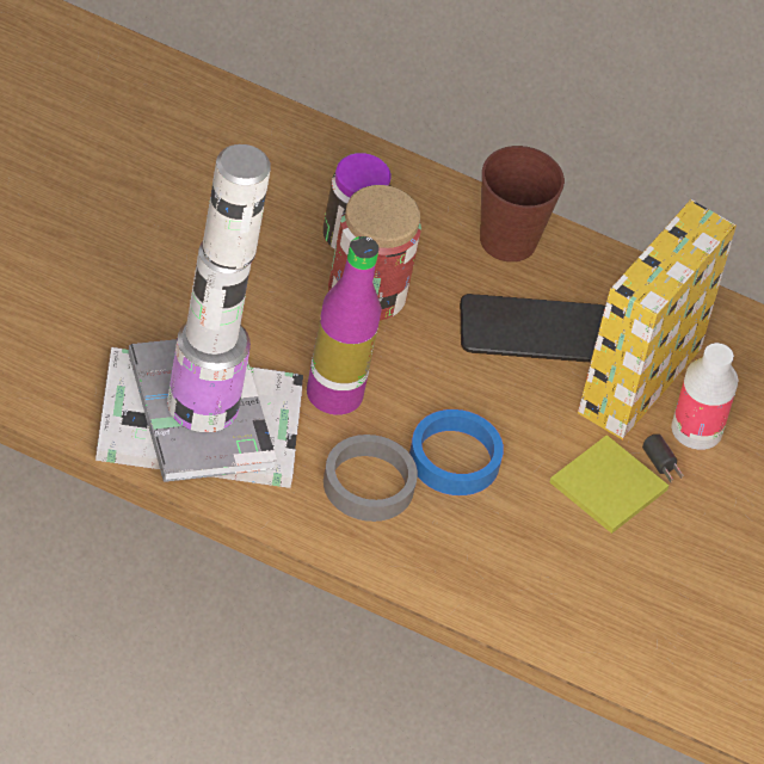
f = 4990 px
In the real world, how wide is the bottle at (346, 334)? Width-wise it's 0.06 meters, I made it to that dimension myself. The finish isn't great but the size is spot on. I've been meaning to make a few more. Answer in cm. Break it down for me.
Real size ≈ 6.0 cm (as stated)
There's nothing to calculate: the width is 6.0 cm.
